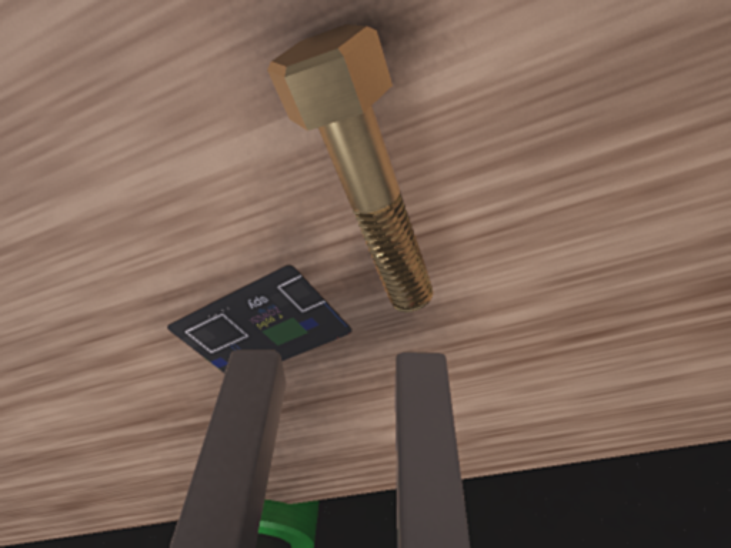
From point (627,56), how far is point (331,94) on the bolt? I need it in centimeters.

10

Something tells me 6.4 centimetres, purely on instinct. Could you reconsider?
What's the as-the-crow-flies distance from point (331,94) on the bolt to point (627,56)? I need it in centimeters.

10

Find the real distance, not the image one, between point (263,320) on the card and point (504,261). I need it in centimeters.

12.4

